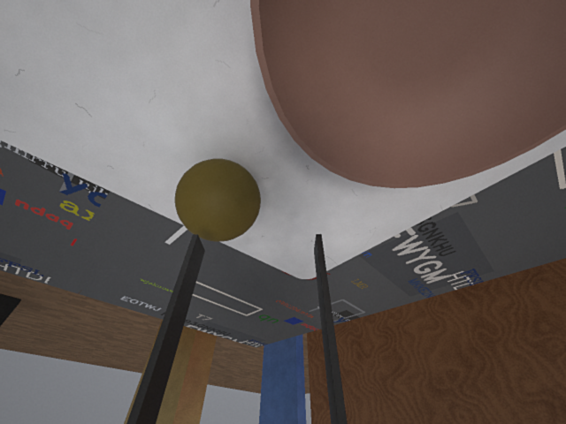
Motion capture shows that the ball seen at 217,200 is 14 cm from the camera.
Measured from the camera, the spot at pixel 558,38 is 11 cm away.
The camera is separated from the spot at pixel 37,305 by 188 cm.
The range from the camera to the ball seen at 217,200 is 14 cm.
